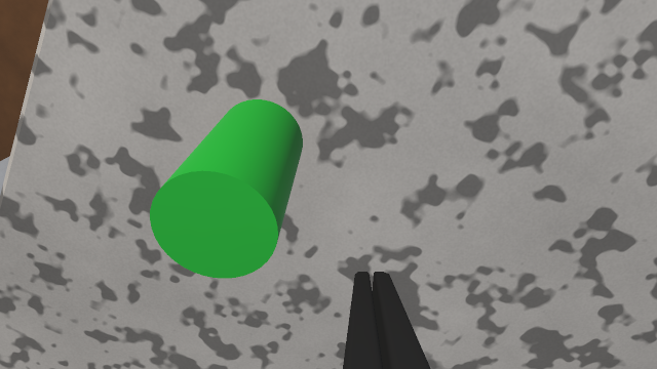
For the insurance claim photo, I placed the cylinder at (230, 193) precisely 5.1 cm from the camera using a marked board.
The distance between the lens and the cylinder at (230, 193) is 5.1 cm.
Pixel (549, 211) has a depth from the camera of 8.6 cm.
